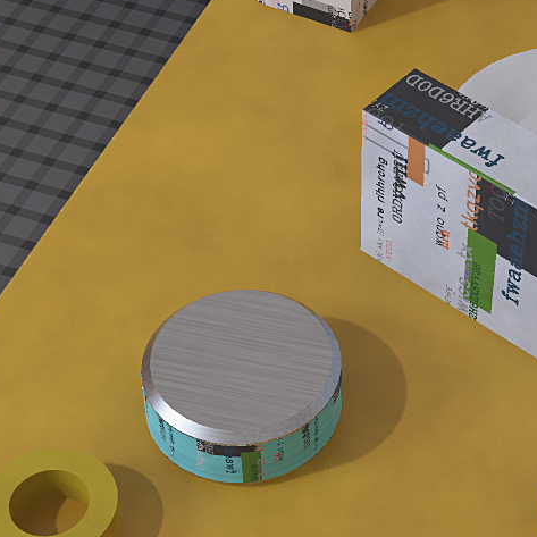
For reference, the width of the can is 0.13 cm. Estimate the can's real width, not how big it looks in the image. About 8.3 cm, going by the photo. Is 0.13 cm a typo?
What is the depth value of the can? Its depth is about 70.9 cm.
